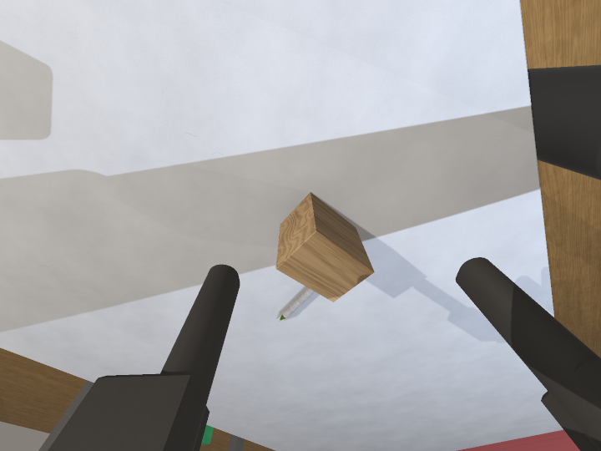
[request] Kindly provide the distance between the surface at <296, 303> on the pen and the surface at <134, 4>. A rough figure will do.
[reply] 30cm.
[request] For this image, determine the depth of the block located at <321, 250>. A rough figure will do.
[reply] 17cm.
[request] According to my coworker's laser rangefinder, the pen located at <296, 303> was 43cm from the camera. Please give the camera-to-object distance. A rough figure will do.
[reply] 43cm.
